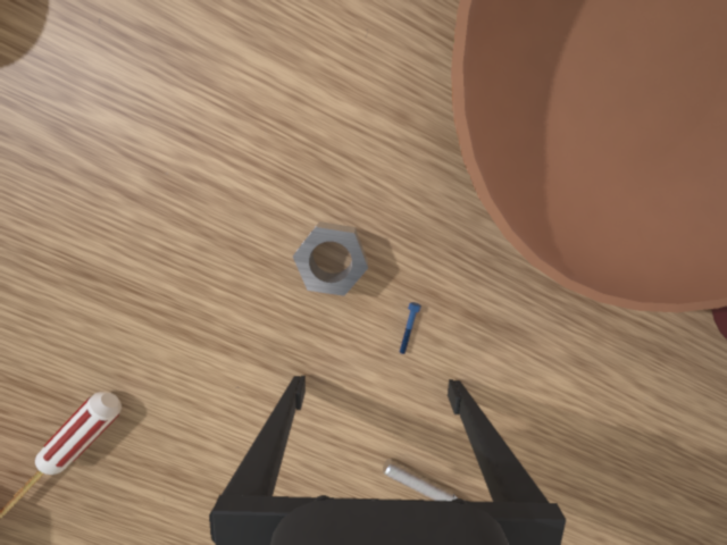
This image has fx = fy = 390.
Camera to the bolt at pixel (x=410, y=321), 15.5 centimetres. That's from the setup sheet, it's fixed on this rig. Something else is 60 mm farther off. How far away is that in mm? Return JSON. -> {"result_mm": 215}
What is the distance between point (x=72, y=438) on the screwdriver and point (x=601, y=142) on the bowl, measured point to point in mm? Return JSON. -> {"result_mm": 231}
